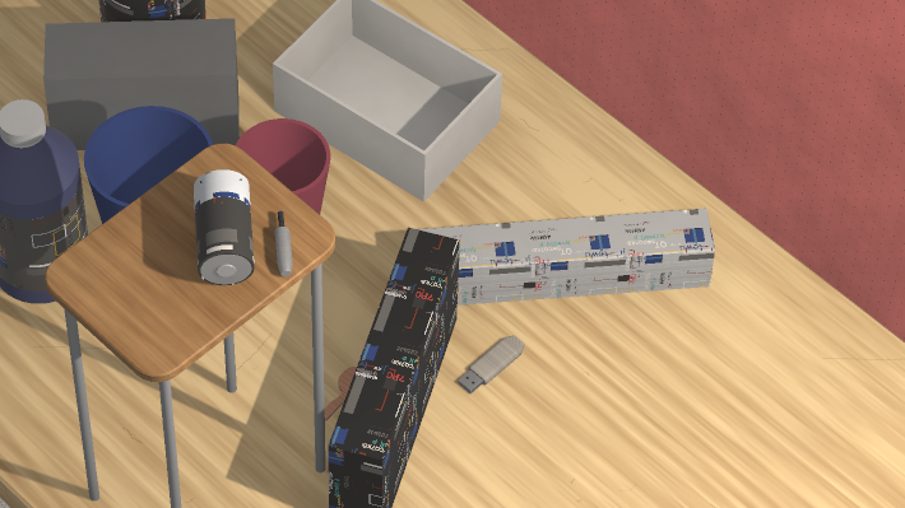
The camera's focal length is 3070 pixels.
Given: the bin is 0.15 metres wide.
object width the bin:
0.15 metres
